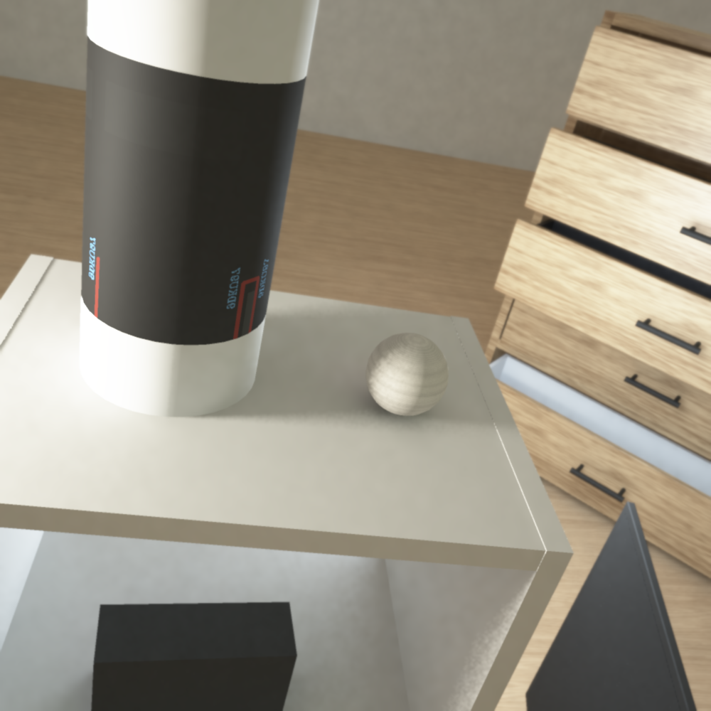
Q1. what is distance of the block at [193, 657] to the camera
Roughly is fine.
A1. 0.41 metres

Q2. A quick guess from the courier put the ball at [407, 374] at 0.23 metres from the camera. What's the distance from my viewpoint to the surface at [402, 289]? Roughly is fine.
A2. 2.05 metres

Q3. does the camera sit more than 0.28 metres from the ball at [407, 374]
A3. yep

